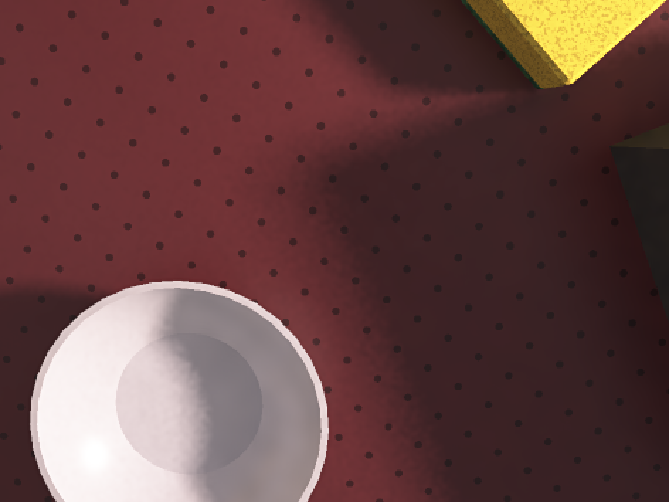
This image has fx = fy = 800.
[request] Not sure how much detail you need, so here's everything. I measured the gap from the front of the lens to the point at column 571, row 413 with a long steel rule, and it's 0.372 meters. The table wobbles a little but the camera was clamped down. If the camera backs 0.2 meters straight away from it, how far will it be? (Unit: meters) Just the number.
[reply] 0.572
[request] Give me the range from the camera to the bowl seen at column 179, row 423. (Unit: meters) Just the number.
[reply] 0.362
